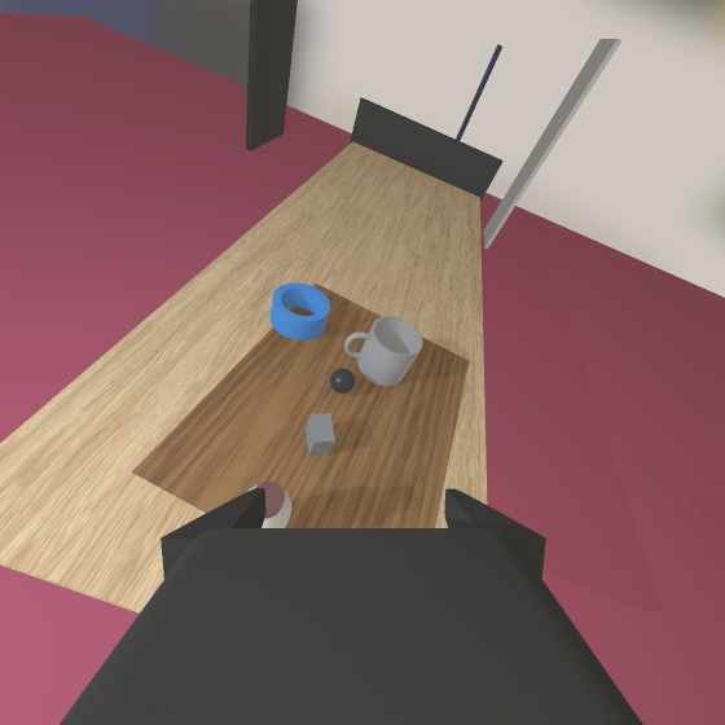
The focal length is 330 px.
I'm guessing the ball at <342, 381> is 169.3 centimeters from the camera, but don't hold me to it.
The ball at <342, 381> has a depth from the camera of 52 centimeters.
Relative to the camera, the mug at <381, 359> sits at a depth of 54.3 centimeters.
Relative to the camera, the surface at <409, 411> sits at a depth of 57 centimeters.
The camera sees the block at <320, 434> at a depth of 44.2 centimeters.
